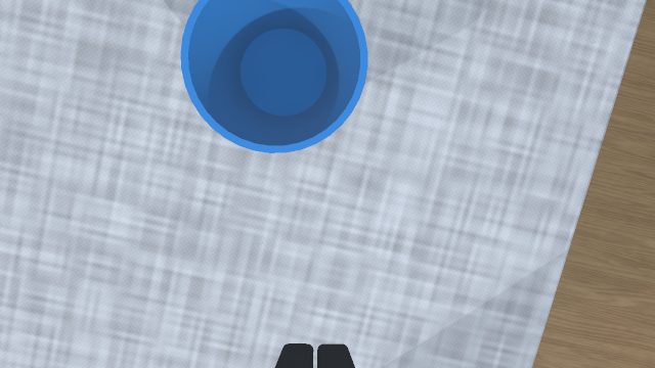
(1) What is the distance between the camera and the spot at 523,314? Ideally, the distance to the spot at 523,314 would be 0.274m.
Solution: About 0.31m
